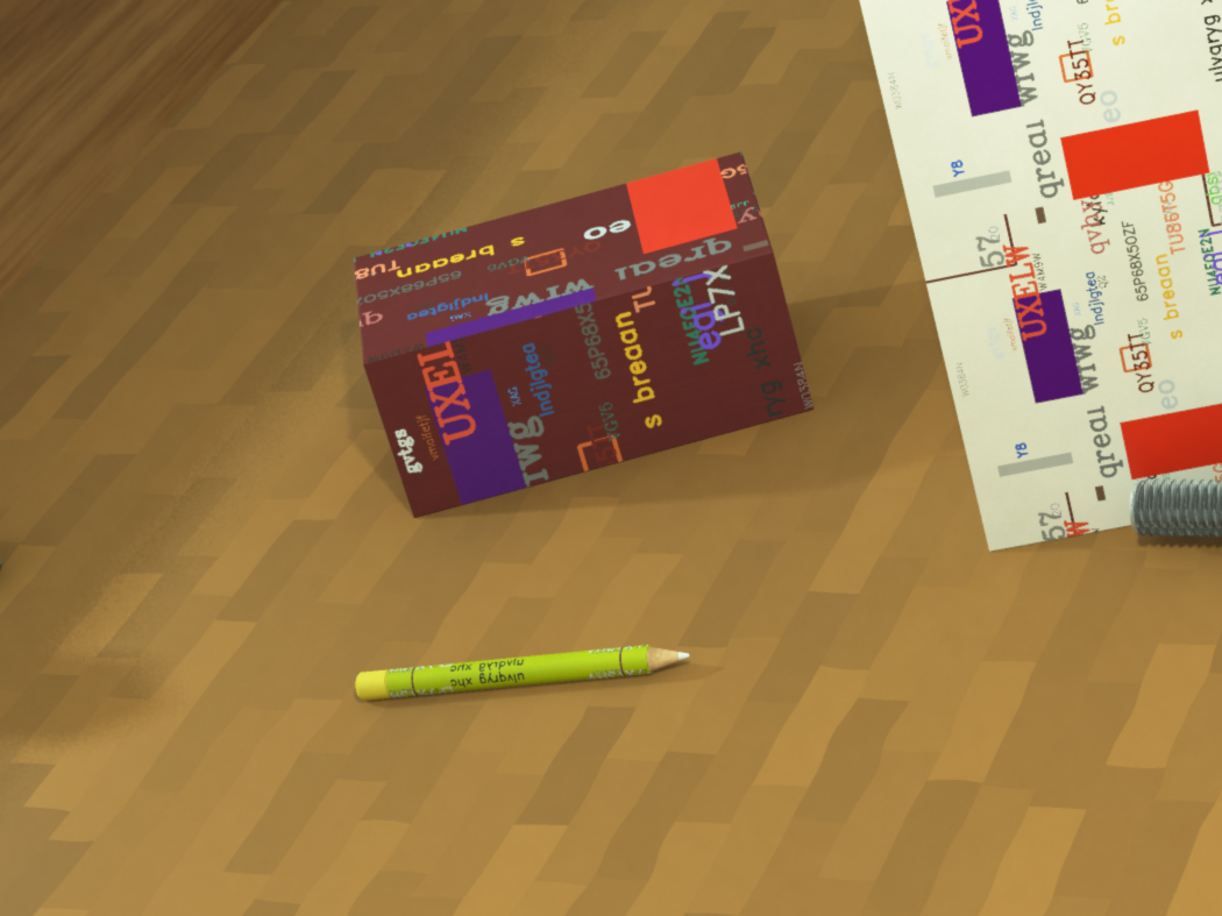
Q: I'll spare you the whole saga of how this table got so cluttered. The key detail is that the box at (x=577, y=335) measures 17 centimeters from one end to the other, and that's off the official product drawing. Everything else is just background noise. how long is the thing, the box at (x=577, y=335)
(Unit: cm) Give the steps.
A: True size ≈ 17.0 cm (from the question)
No estimate is needed, so the answer is 17.0 cm.
